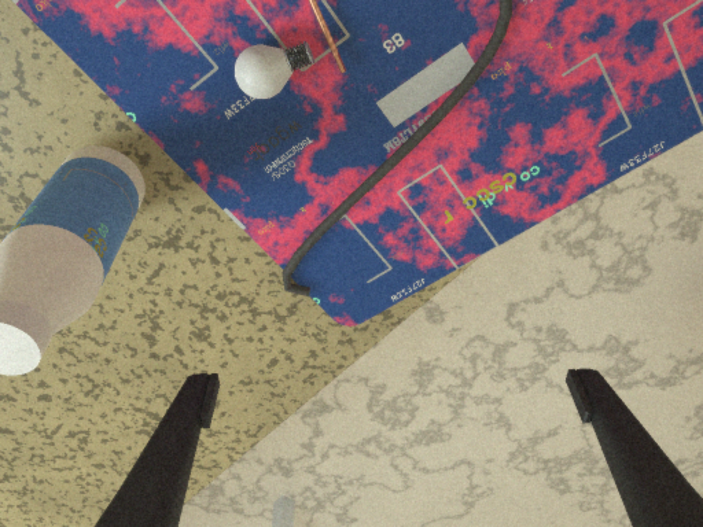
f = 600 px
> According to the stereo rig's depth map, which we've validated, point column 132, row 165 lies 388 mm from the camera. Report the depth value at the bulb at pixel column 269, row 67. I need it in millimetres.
Relative to the camera, the bulb at pixel column 269, row 67 sits at a depth of 331 mm.
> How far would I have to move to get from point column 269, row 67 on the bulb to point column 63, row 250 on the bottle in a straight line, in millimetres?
The straight-line distance between point column 269, row 67 on the bulb and point column 63, row 250 on the bottle is 144 mm.
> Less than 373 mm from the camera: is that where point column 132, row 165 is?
Nope
